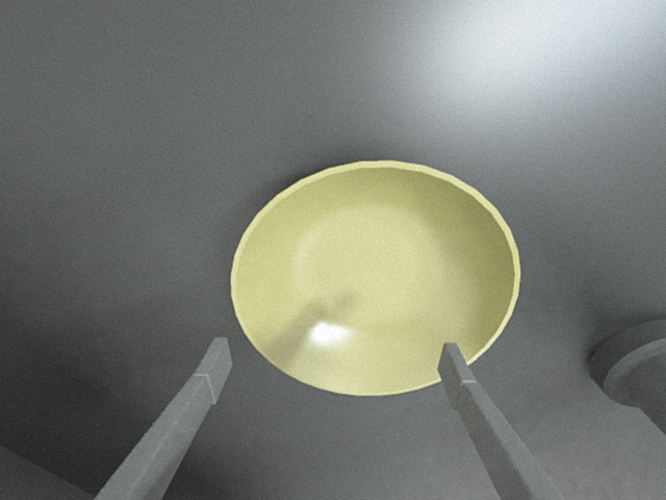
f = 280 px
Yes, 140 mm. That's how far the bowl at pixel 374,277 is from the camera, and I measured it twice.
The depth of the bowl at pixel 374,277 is 140 mm.
